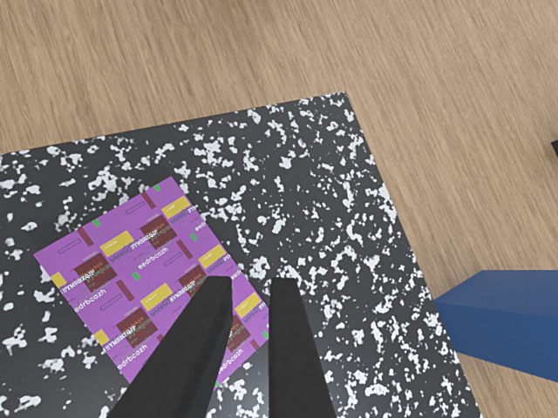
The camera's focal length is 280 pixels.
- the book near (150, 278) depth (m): 0.24
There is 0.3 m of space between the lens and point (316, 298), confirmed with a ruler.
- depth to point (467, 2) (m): 1.87
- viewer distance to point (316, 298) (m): 0.3
